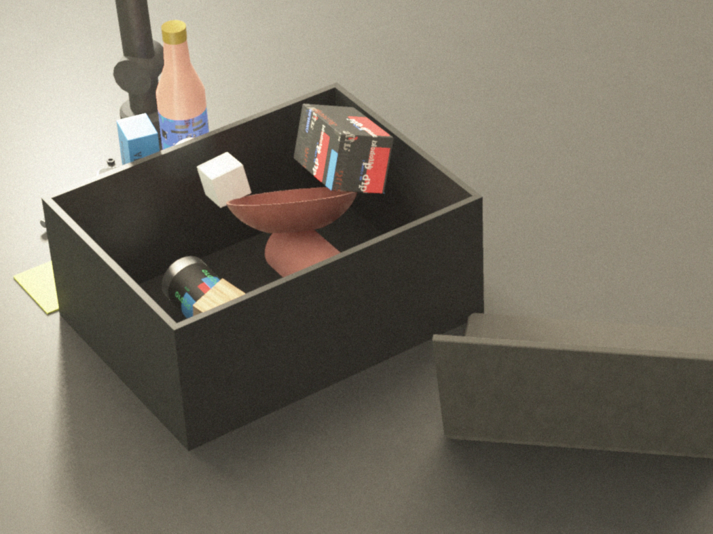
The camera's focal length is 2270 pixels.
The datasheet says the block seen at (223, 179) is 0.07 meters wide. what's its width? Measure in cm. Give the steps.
True size = 7.0 cm, as given
No estimate is needed, so the answer is 7.0 cm.
